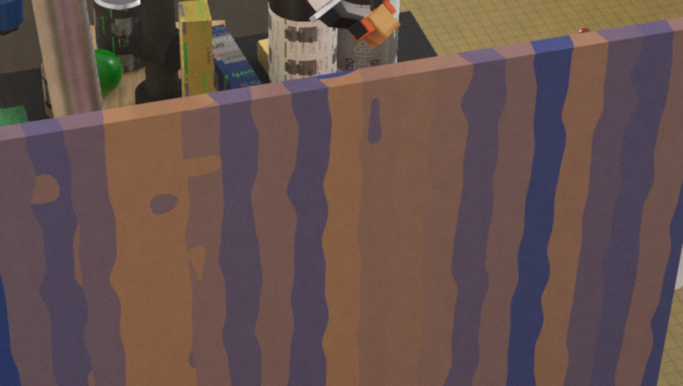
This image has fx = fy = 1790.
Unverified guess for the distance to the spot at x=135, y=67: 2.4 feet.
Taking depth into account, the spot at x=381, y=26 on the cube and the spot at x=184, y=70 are 1.3 feet apart.
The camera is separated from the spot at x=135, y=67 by 7.9 feet.
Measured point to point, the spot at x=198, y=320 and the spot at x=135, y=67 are 2.6 feet apart.
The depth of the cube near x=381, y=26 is 6.1 feet.
